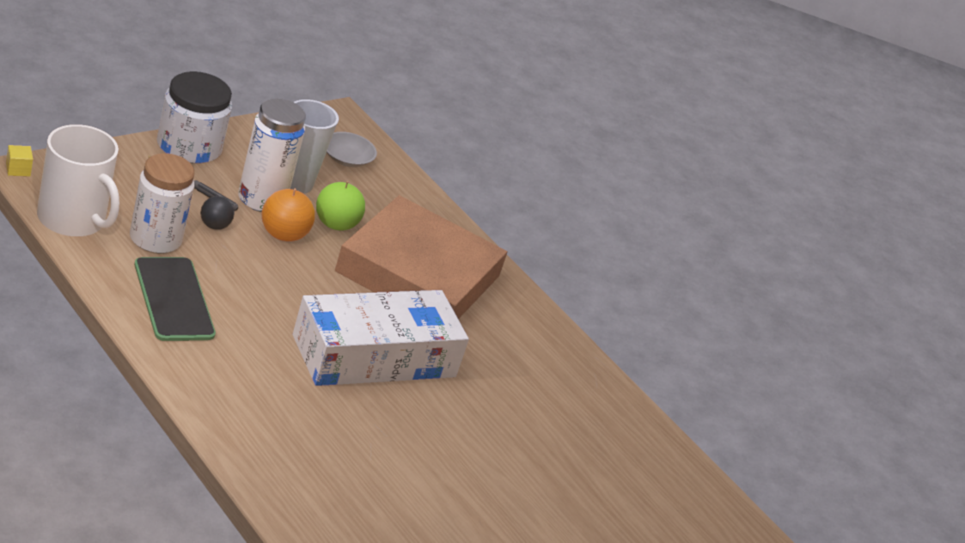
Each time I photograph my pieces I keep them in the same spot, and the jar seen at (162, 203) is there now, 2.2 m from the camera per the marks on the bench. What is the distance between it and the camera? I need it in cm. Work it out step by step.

Distance from the camera = 220.0 cm (as stated)
So the depth is 220.0 cm.
